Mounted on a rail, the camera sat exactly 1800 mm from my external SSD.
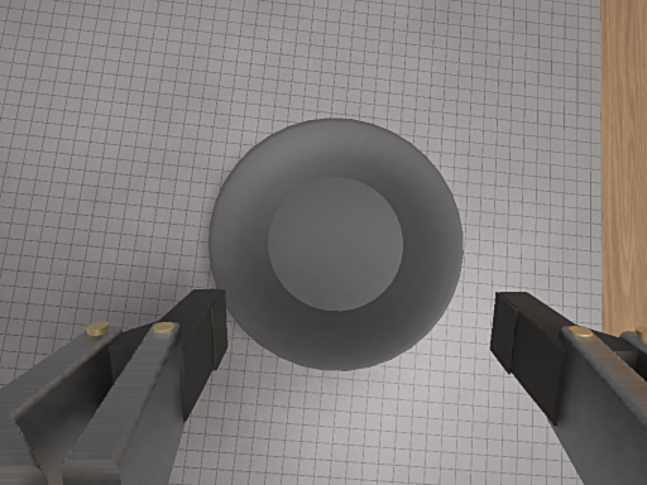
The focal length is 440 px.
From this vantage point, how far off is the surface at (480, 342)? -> 253 mm.
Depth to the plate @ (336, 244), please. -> 251 mm.
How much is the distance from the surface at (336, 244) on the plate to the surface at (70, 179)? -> 158 mm.
